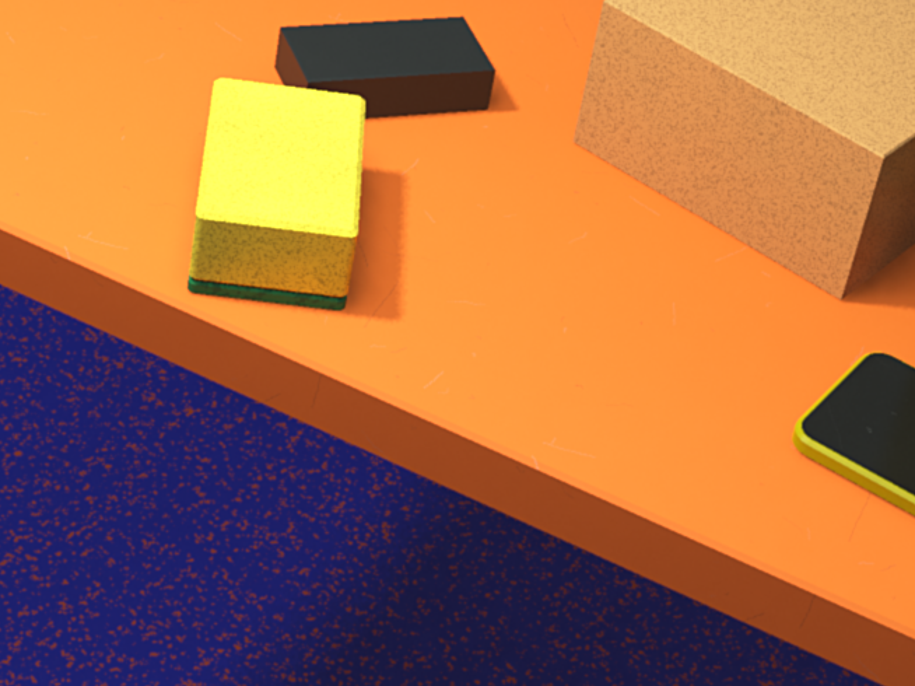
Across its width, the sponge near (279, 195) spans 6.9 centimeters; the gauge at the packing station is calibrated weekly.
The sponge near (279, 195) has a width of 6.9 centimeters.
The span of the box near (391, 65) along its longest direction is 10.3 centimeters.
